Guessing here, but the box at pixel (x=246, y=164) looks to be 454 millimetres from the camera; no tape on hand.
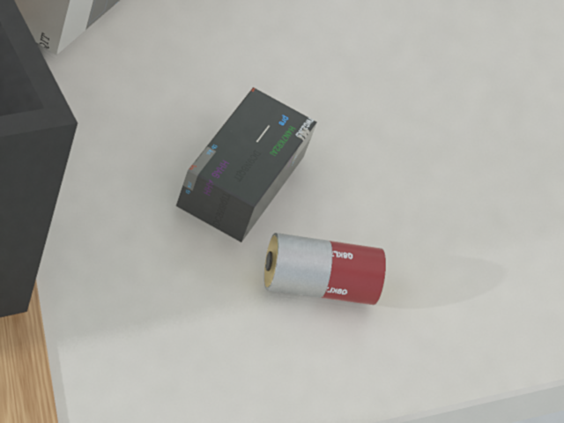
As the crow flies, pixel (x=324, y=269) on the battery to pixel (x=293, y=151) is 66 millimetres.
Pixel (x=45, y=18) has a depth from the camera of 1002 millimetres.
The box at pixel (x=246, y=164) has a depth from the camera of 965 millimetres.
